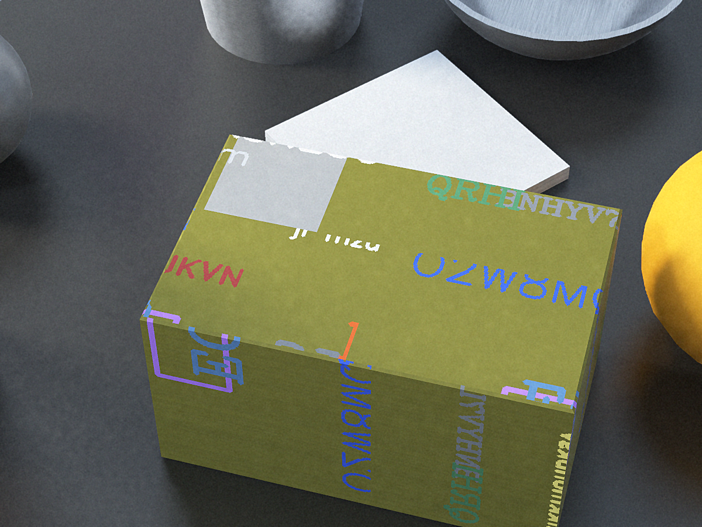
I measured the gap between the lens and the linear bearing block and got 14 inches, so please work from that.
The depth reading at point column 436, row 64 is 24 inches.
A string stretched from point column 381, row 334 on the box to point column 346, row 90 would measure 7 inches.
